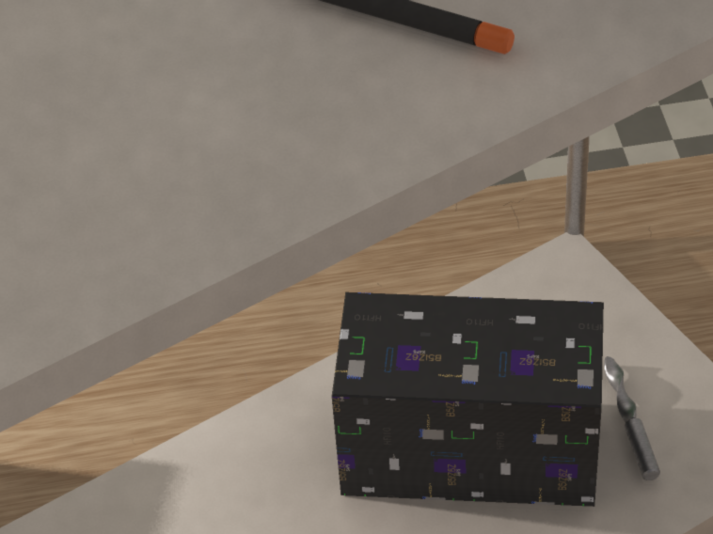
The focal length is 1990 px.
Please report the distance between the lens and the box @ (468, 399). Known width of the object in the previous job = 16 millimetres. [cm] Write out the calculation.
Real size ~ 12.0 cm
Edge pixels: (332, 392), (601, 404)
Size in pixels = sqrt((601 - 332)**2 + (404 - 392)**2) = 269 px
Distance from the camera = focal length * real size / size in pixels = 1990 * 12.0 / 269 = 88.8 cm
